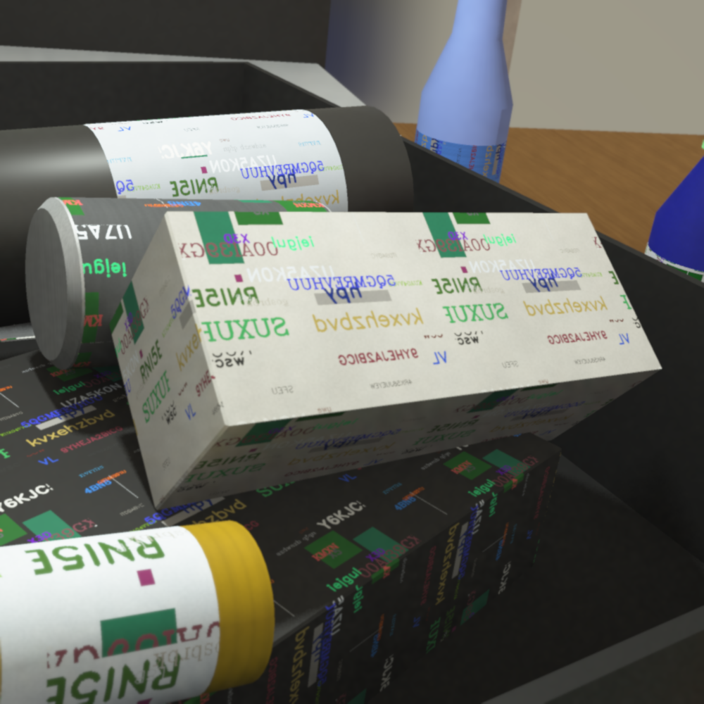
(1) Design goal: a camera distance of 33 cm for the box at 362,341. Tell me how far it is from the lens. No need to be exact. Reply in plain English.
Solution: Estimated at 29 cm.
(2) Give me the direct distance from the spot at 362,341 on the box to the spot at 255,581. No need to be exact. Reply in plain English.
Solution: About 9 cm.
